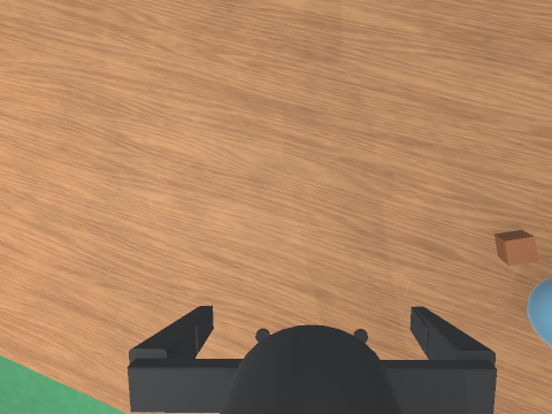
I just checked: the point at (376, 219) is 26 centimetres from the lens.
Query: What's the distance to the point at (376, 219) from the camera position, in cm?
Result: 26 centimetres.
